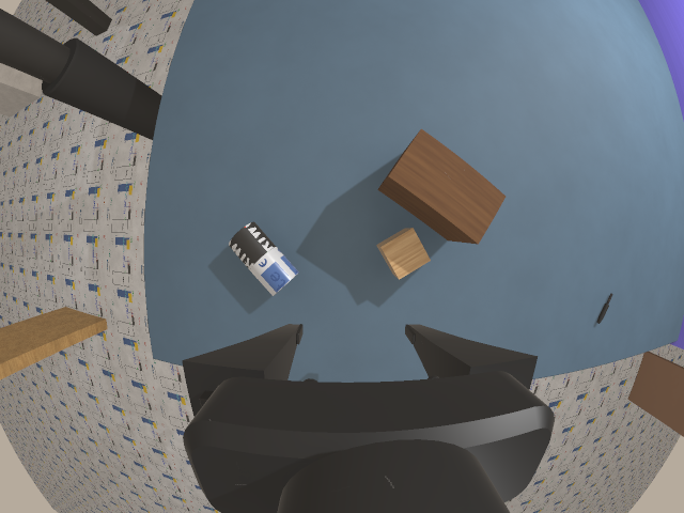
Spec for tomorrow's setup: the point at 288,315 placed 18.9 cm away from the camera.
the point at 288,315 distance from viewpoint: 21.6 cm
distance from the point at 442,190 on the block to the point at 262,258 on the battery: 12.4 cm
